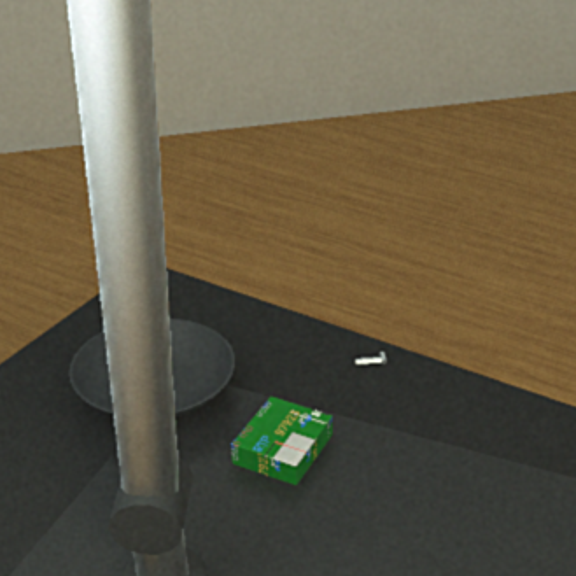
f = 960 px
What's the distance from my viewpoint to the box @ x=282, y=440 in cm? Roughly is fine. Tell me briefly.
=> Looks like 95 centimetres.
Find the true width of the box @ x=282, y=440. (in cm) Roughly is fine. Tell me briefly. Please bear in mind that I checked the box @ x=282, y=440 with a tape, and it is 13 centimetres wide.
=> Based on your figure, 13 centimetres.
